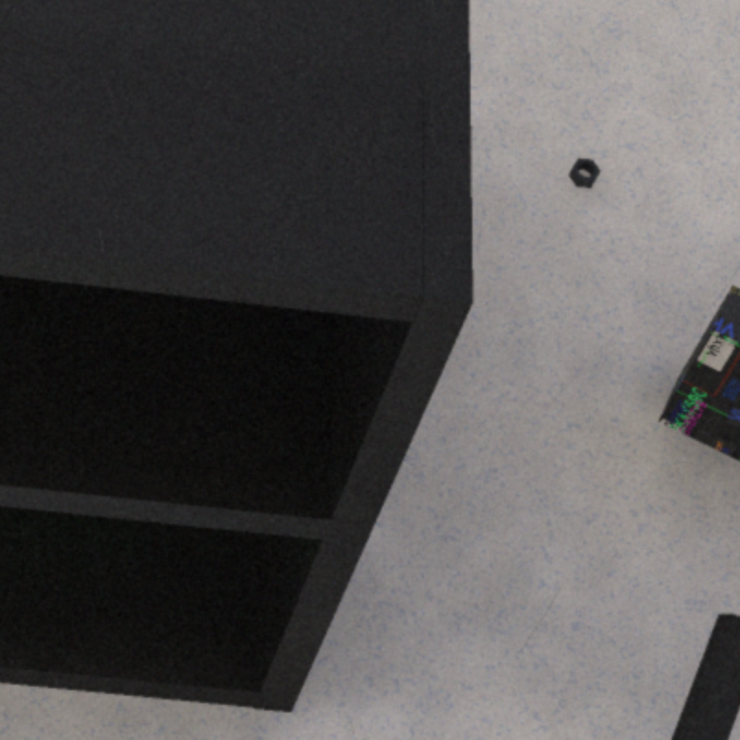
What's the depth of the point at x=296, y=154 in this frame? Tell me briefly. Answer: The point at x=296, y=154 has a depth from the camera of 923 mm.
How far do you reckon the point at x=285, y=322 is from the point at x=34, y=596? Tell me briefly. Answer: Taking depth into account, the point at x=285, y=322 and the point at x=34, y=596 are 188 mm apart.
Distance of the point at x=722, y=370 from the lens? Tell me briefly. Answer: Measured from the camera, the point at x=722, y=370 is 1256 mm away.
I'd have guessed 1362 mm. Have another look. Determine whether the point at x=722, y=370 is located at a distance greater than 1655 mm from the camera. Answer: No
